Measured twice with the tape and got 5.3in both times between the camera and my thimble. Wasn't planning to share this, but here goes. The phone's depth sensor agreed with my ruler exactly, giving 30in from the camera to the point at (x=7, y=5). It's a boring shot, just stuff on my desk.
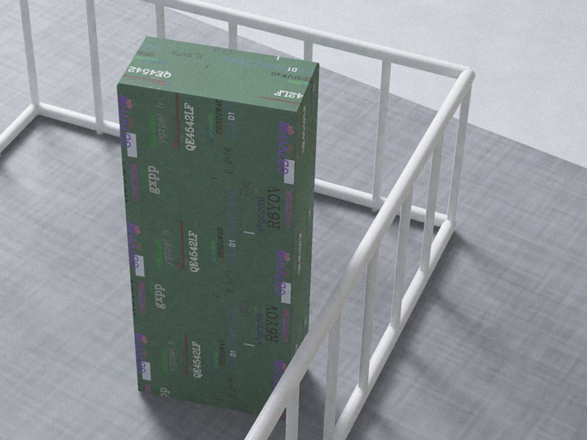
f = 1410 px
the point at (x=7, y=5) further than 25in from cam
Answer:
yes
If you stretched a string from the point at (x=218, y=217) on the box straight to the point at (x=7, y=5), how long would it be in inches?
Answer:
13
